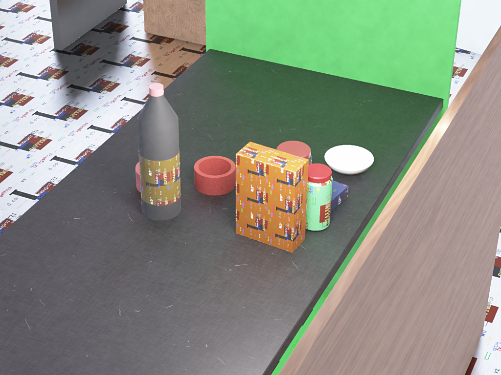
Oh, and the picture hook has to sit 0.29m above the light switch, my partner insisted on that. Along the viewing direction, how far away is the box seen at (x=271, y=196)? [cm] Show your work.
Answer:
Real size ≈ 21.2 cm
Opposite edges: (268, 244), (272, 148)
Size in pixels = √((272 − 268)² + (244 − 148)²) = 96 px
Focal length ≈ 1080 px
Distance = focal length × real size ÷ size in pixels = 1080 × 21.2 ÷ 96 = 238.5 cm
